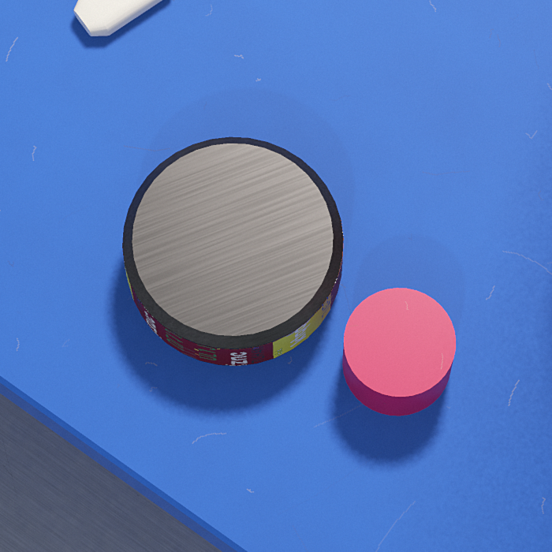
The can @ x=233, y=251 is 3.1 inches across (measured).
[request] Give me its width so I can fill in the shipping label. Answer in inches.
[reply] 3.1 inches.
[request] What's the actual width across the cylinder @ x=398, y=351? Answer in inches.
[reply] About 1.5 inches.
